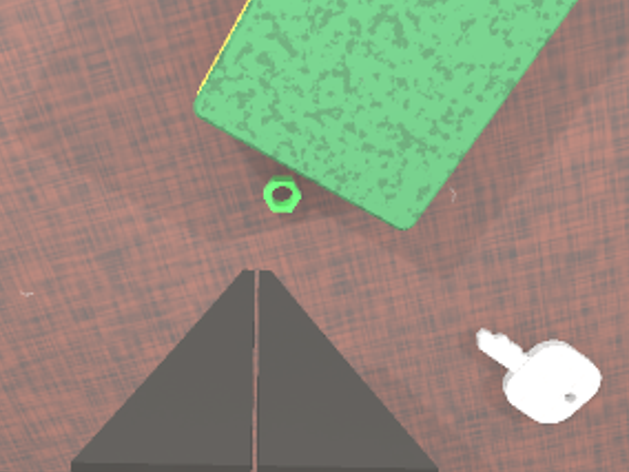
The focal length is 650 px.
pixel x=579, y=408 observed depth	237mm
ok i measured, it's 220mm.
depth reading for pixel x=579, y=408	220mm
